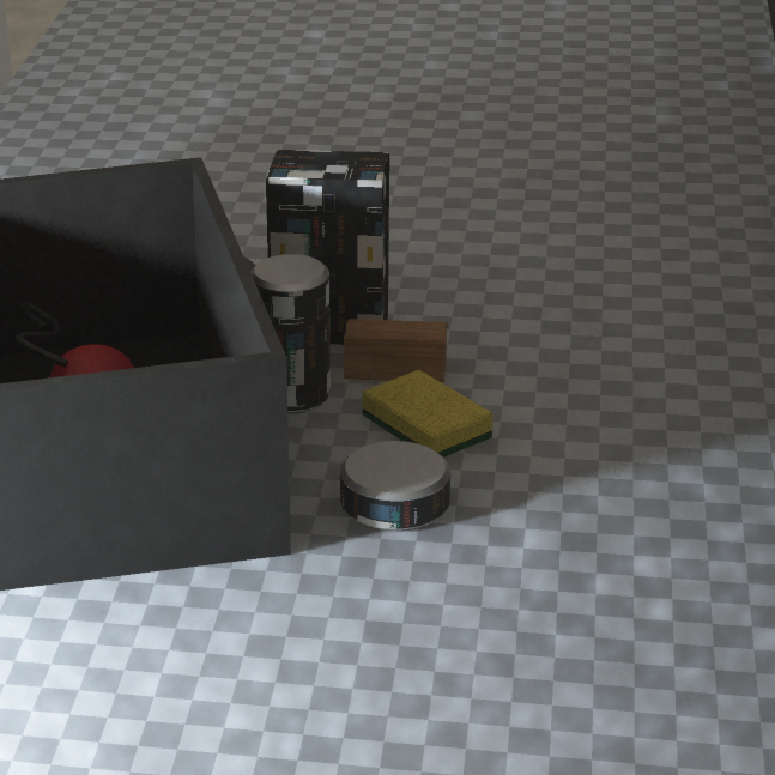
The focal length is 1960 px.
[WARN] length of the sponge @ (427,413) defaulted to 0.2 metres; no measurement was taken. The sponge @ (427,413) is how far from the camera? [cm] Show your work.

Actual size ≈ 10.0 cm
Edges: (378, 386), (476, 444)
Size in the image = √((476 − 378)² + (444 − 386)²) = 114 px
Distance from the camera = focal length × actual size ÷ size in the image = 1960 × 10.0 ÷ 114 = 171.9 cm
